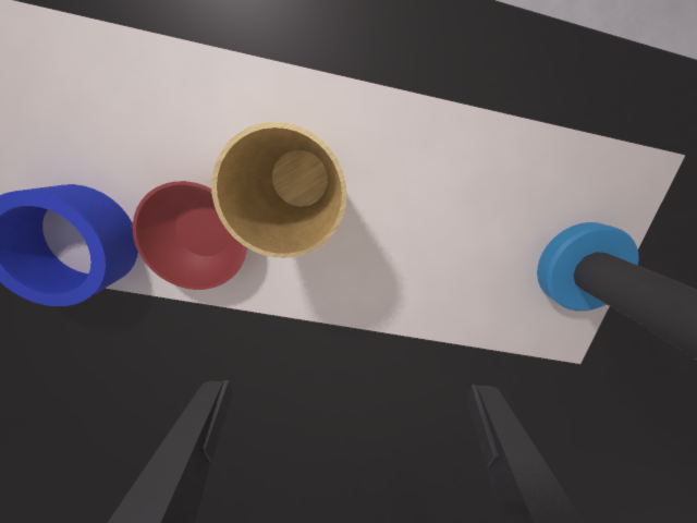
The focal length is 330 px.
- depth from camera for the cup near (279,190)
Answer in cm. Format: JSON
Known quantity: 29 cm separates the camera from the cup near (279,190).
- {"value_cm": 29}
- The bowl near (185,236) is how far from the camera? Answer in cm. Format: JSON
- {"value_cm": 30.1}
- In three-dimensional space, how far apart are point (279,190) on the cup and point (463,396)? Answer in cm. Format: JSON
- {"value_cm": 30.5}
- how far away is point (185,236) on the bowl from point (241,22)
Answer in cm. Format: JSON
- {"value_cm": 18.3}
